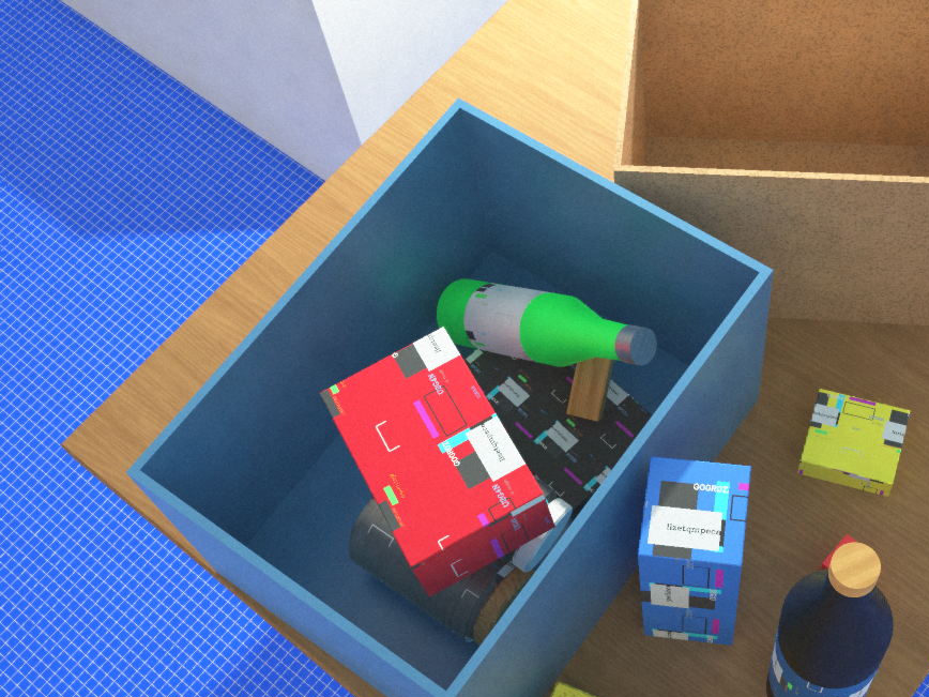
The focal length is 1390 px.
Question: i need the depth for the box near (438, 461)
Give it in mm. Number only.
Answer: 1010

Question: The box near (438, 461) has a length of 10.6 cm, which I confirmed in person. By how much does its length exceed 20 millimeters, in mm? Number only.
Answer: 86

